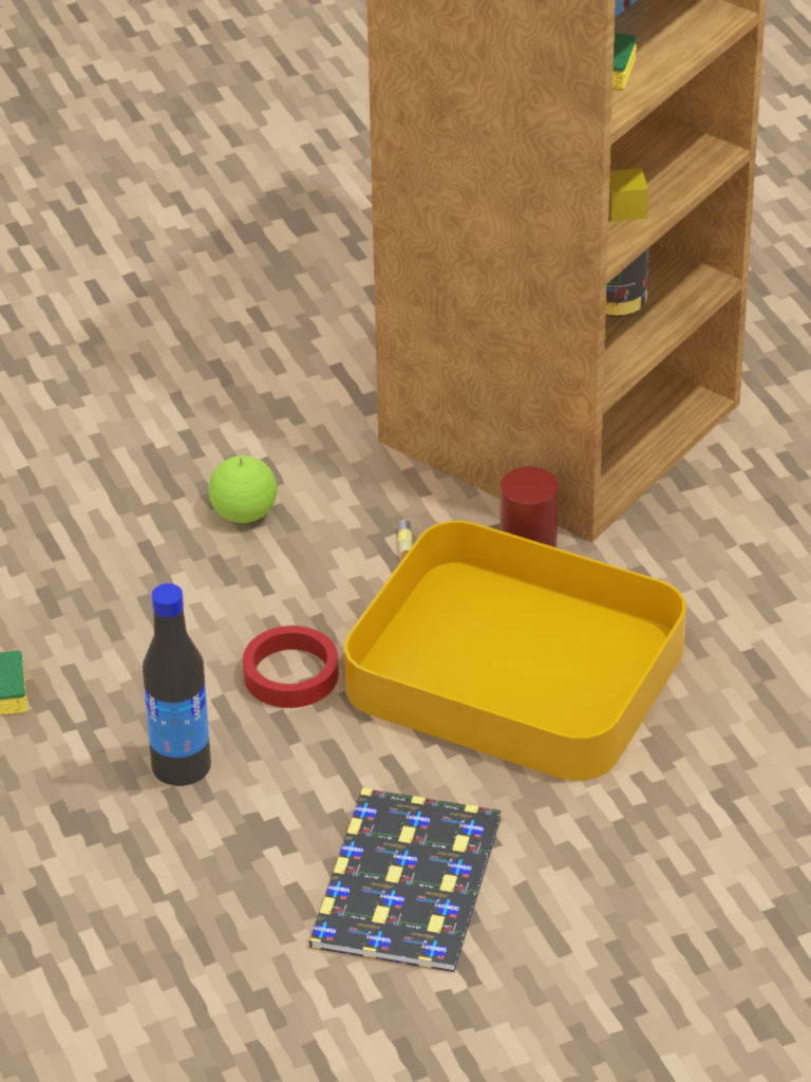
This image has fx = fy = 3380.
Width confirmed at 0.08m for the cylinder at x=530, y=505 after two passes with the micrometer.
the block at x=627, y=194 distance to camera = 4.68m.
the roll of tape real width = 0.13m.
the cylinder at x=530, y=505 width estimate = 0.08m.
